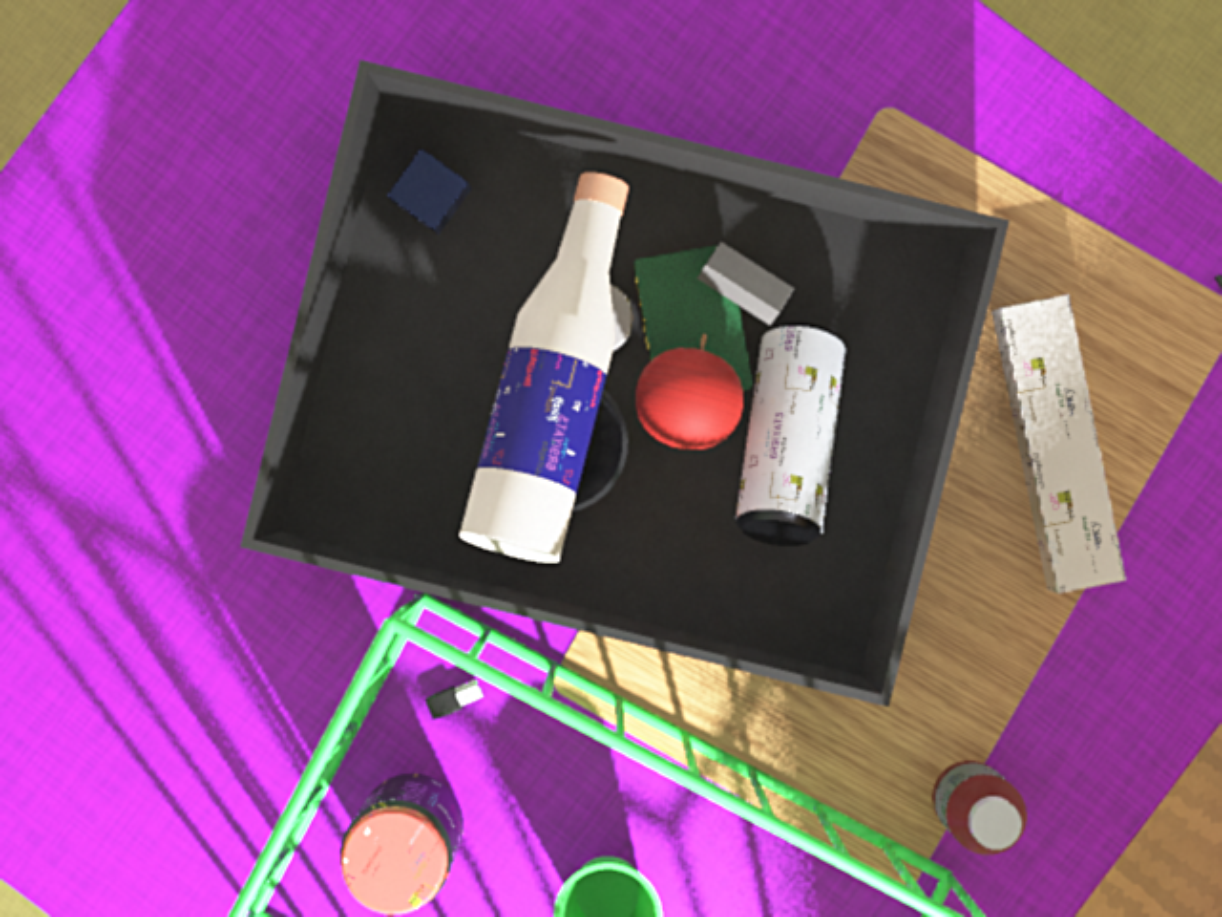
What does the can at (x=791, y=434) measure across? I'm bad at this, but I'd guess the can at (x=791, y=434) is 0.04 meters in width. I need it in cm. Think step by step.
Distance ≈ 142.2 cm
Endpoints: (749, 428), (832, 440)
Size in pixels = √((832 - 749)² + (440 - 428)²) = 84 px
Focal length ≈ 2290 px
True size = distance × size in pixels / focal length = 142.2 × 84 / 2290 = 5.2 cm
